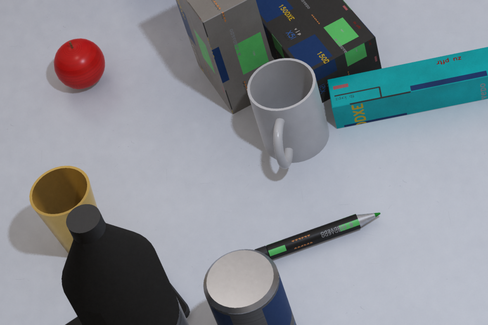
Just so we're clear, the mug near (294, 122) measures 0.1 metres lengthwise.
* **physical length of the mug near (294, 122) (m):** 0.1
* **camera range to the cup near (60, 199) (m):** 1.3
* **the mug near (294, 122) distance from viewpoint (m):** 1.3
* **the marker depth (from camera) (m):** 1.3
